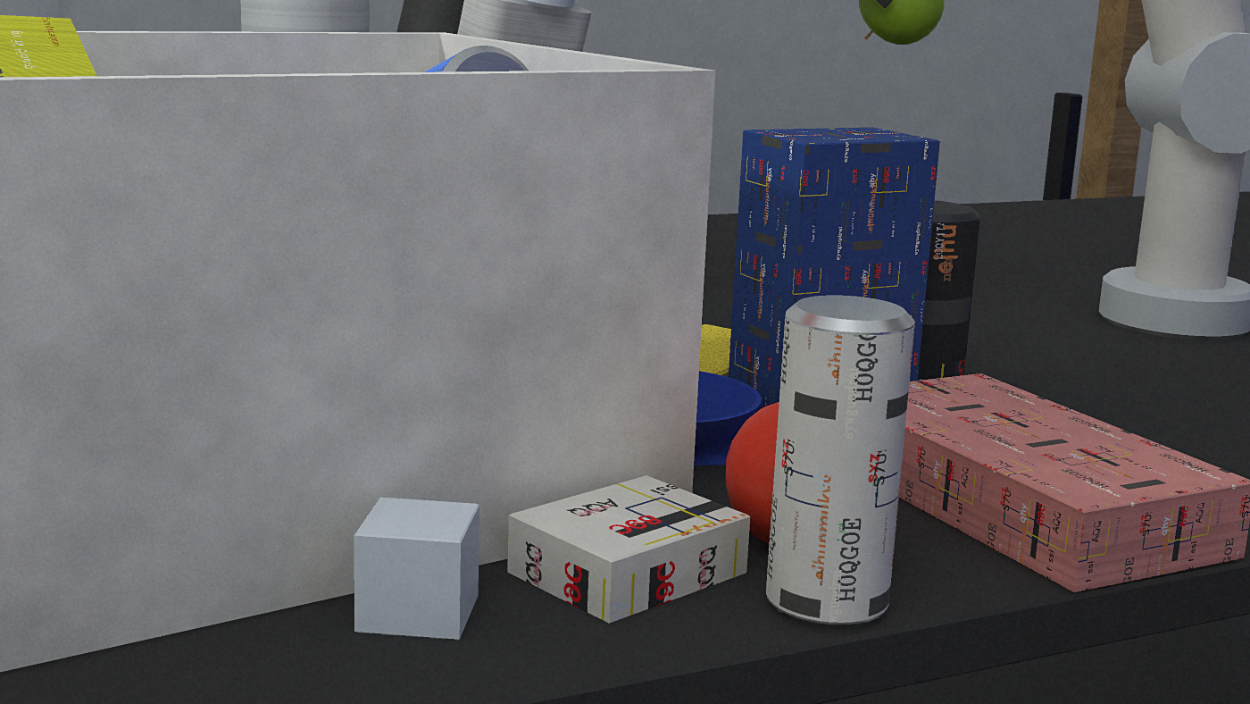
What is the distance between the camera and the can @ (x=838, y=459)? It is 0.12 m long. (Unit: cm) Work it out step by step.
Real size ≈ 12.0 cm, as given
Edges: (821, 627), (852, 296)
Apparent size = √((852 - 821)² + (627 - 296)²) = 332 px
Focal length ≈ 1500 px
Distance = focal length × real size / apparent size = 1500 × 12.0 / 332 = 54.2 cm
